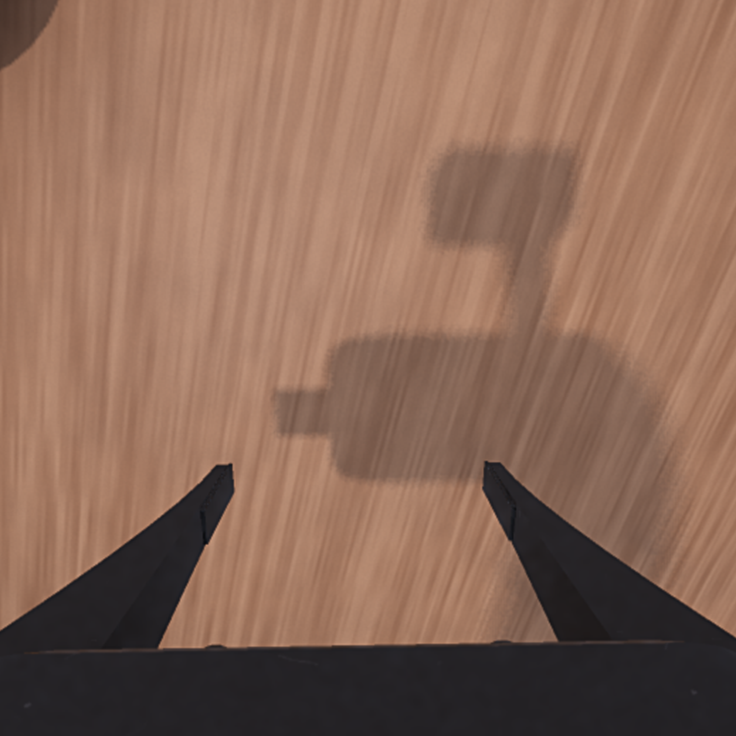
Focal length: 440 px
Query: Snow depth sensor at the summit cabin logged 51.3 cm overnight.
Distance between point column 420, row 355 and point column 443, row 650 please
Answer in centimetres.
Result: 14.6
